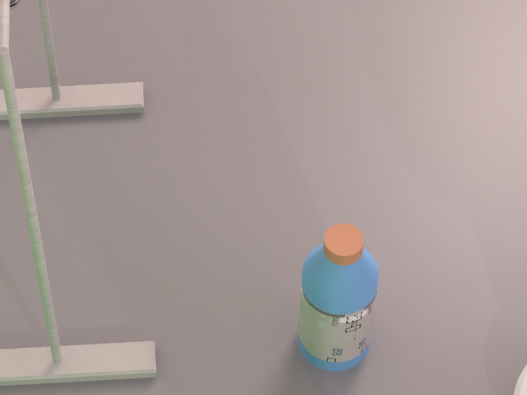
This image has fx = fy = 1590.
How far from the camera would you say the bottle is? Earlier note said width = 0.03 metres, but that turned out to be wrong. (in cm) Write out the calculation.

Physical span ~ 5.8 cm
Edge pixels: (300, 292), (374, 301)
Apparent span = sqrt((374 - 300)**2 + (301 - 292)**2) = 75 px
Distance = focal length * physical span / apparent span = 1590 * 5.8 / 75 = 123.0 cm
